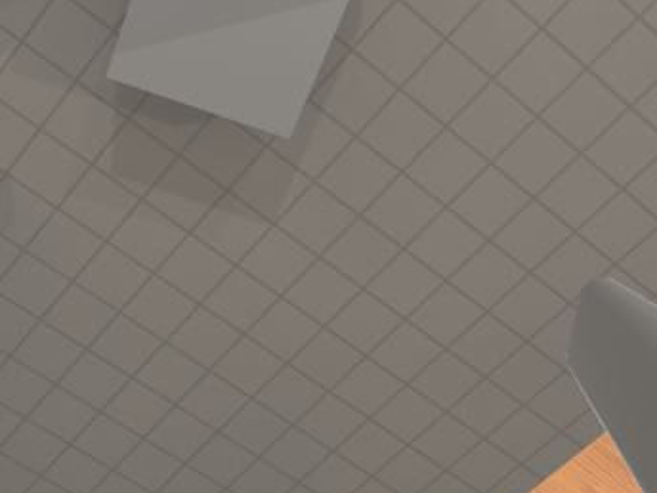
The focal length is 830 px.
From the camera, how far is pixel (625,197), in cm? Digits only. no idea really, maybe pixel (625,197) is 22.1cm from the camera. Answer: 18.8
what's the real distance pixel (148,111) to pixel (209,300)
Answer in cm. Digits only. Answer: 4.7
